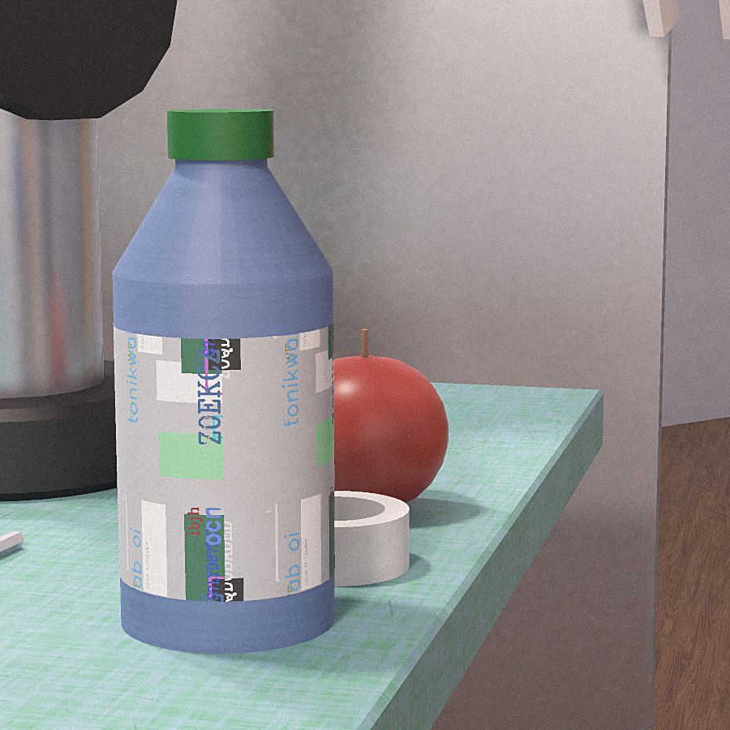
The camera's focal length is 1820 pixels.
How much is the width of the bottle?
6 cm
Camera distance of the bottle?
49 cm
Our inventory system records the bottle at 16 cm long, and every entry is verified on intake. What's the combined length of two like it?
32 cm
